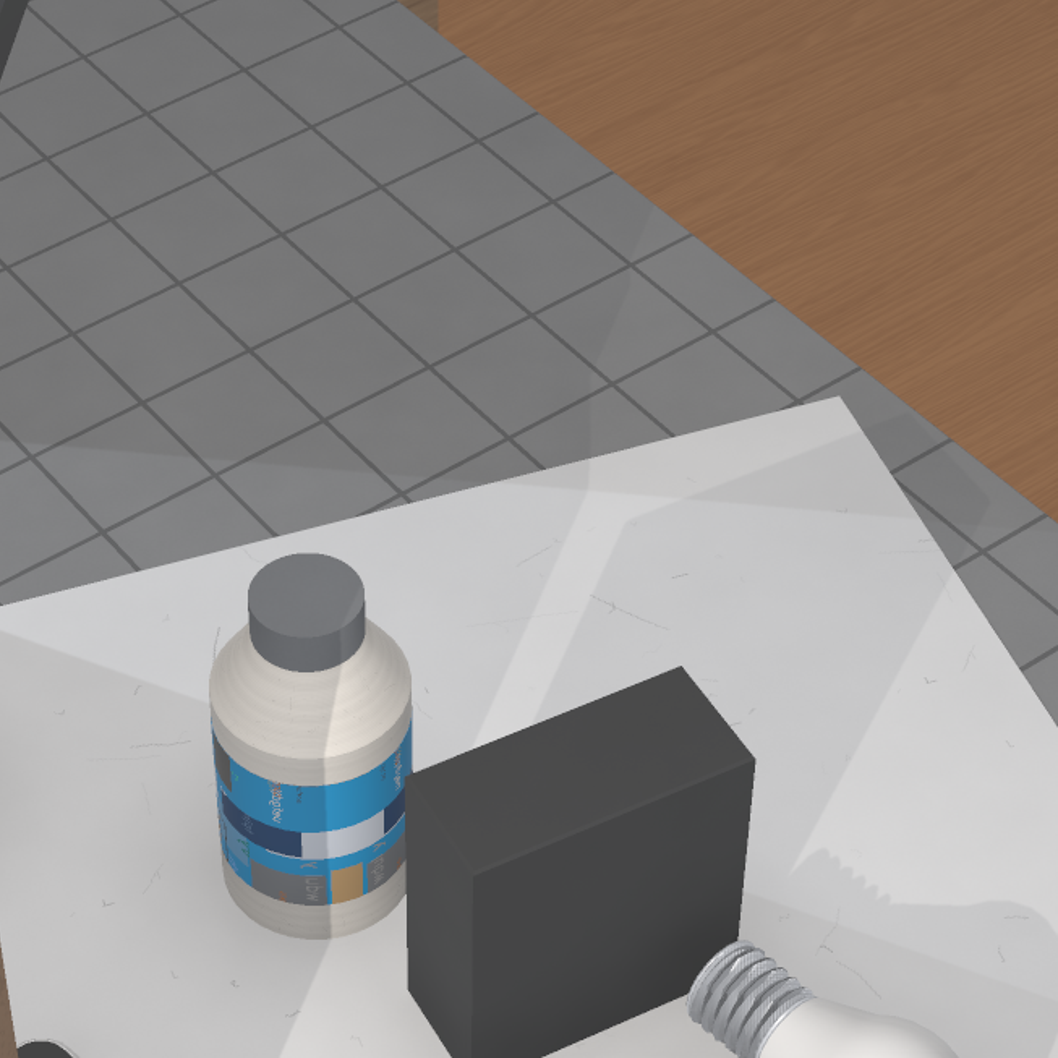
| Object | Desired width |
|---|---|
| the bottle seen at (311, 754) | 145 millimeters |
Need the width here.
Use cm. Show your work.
Depth ~ 85.5 cm
Edge pixels: (212, 748), (411, 743)
Apparent size = sqrt((411 - 212)**2 + (748 - 743)**2) = 199 px
Focal length ~ 3260 px
Physical size = depth * apparent size / focal length = 85.5 * 199 / 3260 = 5.2 cm
